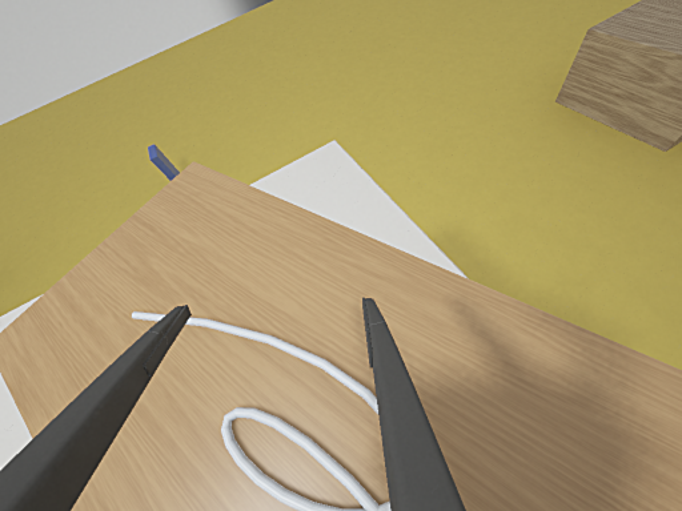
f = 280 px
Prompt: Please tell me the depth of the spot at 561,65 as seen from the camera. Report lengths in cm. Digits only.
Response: 176.5

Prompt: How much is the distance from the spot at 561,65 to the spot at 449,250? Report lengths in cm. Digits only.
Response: 157.2

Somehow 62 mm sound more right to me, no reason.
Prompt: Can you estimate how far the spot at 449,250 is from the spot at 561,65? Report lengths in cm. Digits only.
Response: 157.2

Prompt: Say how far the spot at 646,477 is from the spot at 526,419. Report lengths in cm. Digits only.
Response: 5.7

